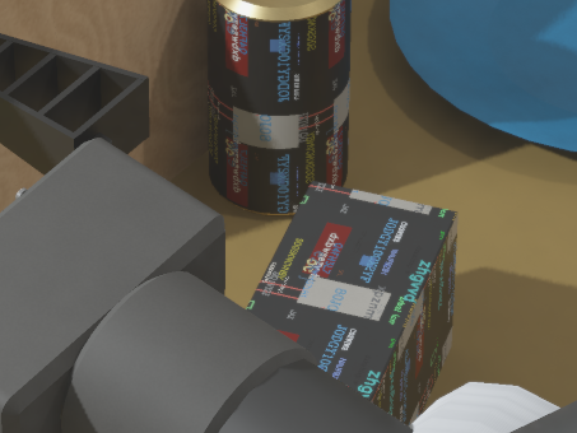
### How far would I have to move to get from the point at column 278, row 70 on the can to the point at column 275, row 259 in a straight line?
11.9 centimetres.

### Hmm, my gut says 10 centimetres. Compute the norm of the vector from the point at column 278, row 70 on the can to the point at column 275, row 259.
11.9 centimetres.

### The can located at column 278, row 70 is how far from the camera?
151.2 centimetres.

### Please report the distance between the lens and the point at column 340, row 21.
151.3 centimetres.

